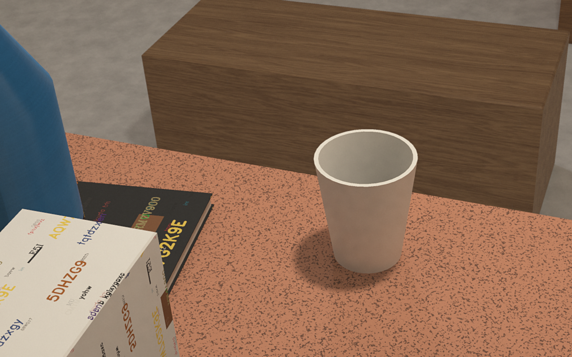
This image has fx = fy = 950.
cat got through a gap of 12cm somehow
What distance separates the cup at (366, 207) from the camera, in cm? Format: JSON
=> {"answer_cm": 64.2}
